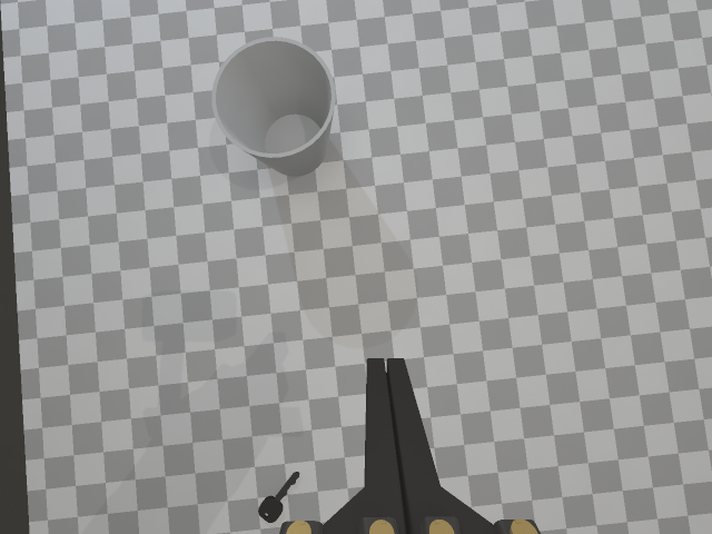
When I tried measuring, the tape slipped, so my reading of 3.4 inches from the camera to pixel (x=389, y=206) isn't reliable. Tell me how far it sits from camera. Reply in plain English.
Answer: The distance between the lens and pixel (x=389, y=206) is 12.7 inches.
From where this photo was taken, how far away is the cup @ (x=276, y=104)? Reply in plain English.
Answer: The cup @ (x=276, y=104) has a depth from the camera of 12 inches.
